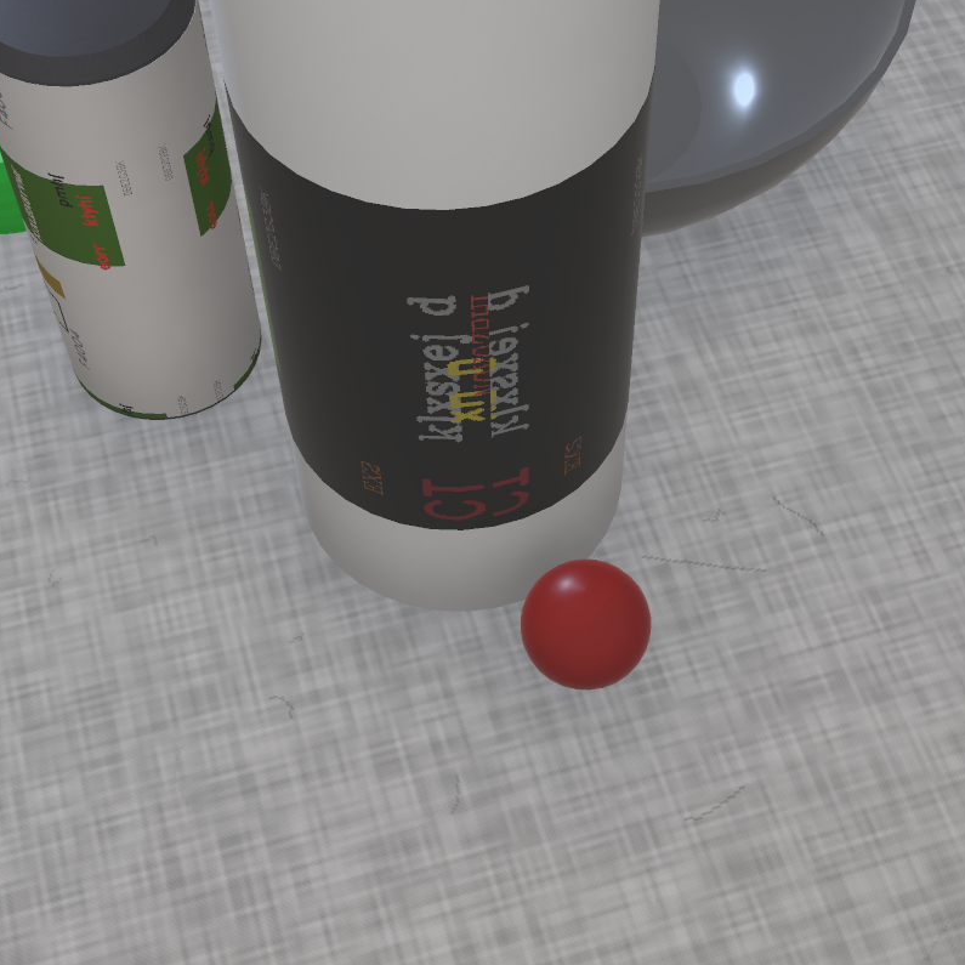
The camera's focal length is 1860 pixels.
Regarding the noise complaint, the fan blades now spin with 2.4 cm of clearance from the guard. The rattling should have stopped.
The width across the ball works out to 3.2 cm.
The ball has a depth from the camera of 45 cm.
